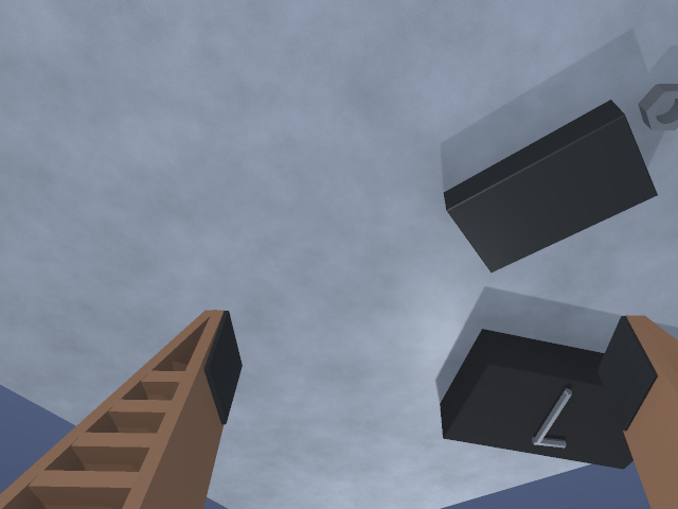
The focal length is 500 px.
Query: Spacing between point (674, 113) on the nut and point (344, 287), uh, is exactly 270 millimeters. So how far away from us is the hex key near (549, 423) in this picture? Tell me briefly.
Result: 447 millimeters.
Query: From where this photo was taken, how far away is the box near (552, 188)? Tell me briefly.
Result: It's 323 millimeters away.
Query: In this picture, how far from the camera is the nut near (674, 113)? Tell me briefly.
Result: 303 millimeters.
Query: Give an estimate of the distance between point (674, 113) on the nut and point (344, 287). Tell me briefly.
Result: The answer is 270 millimeters.
